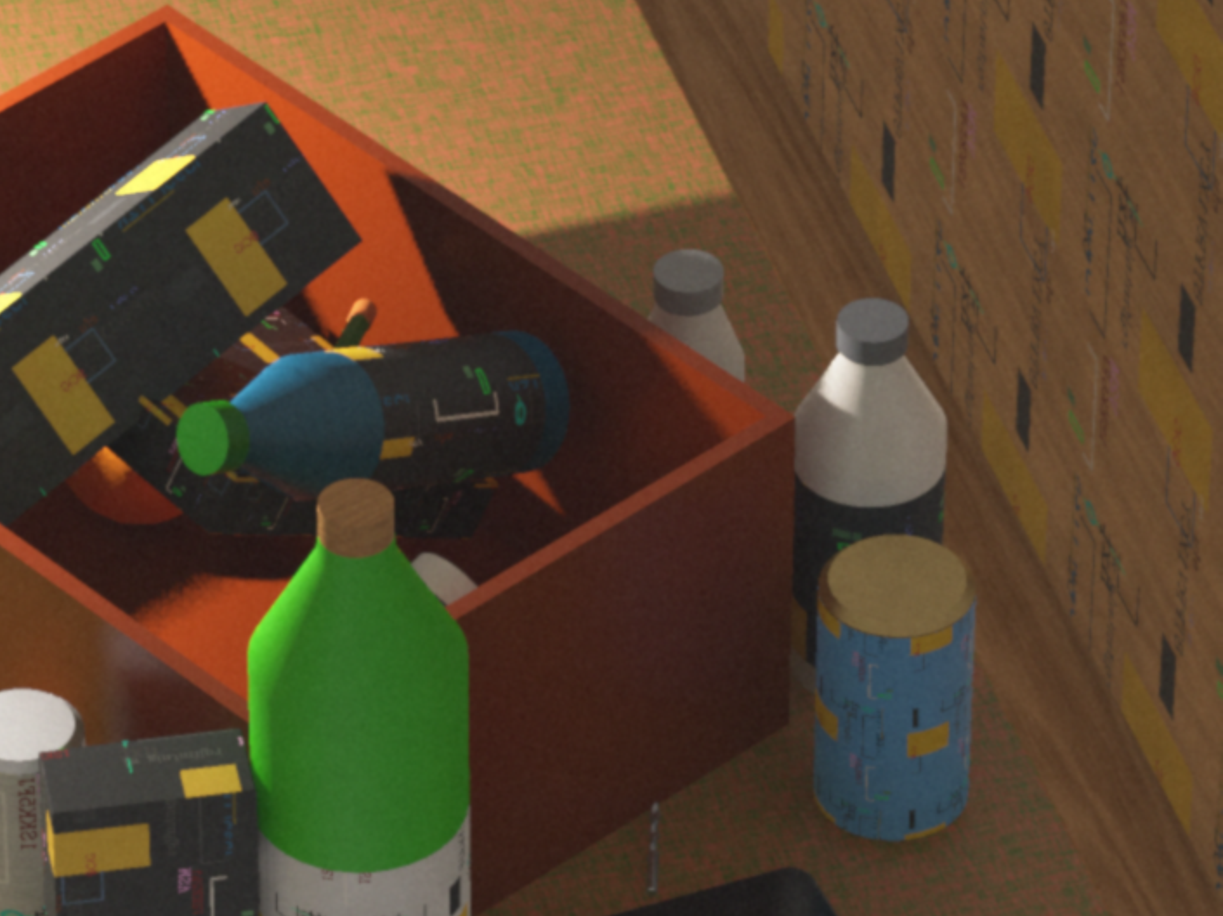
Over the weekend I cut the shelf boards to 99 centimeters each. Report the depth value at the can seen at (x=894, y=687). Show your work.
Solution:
Real size ≈ 13.4 cm
Endpoints: (887, 842), (899, 535)
Size in pixels = √((899 − 887)² + (842 − 535)²) = 307 px
Focal length ≈ 9860 px
Depth = focal length × real size ÷ size in pixels = 9860 × 13.4 ÷ 307 = 430.4 cm
